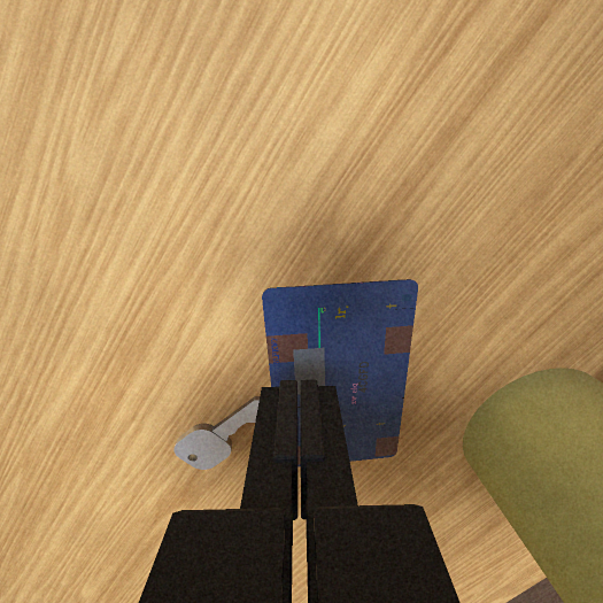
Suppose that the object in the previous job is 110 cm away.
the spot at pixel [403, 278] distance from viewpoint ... 9.6 cm
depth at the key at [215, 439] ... 11.2 cm
